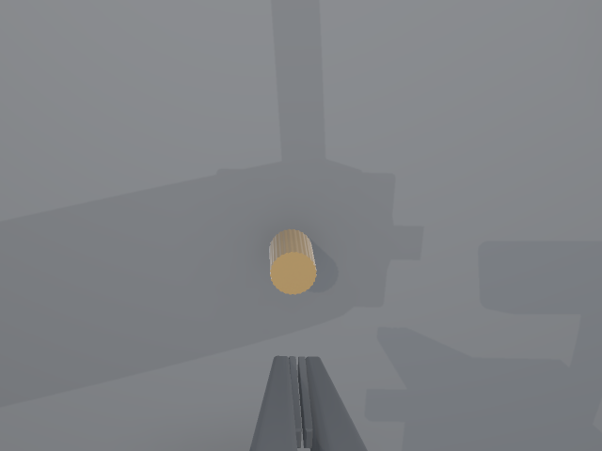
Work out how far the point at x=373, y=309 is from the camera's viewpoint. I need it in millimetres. The depth is 278 mm.
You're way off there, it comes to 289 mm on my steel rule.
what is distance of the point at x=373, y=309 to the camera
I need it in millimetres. Based on your figure, 289 mm.
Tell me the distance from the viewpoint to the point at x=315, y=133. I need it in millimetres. 261 mm from the camera.
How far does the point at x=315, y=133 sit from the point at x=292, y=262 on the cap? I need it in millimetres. Straight line: 54 mm.
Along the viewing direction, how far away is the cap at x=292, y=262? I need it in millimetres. Depth: 251 mm.
